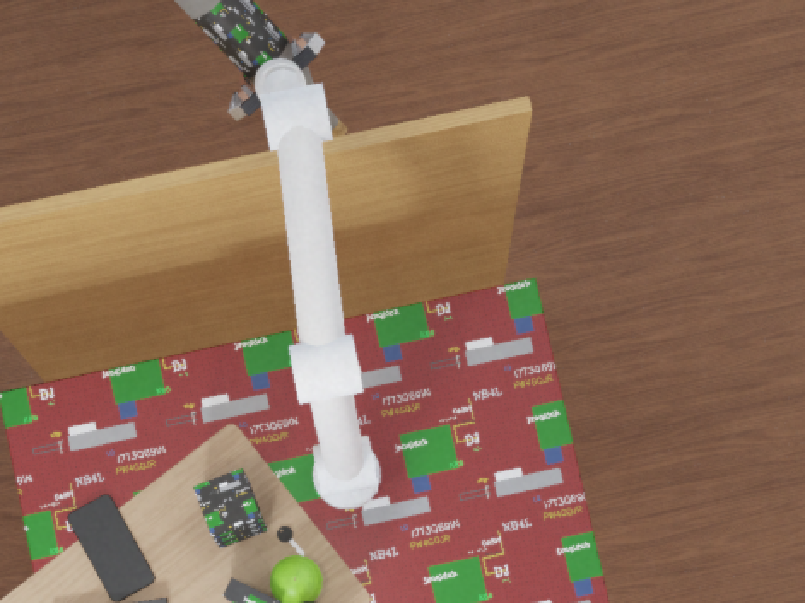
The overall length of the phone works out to 0.14 metres.
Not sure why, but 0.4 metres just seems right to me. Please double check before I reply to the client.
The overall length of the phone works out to 0.14 metres.
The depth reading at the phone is 3.9 metres.
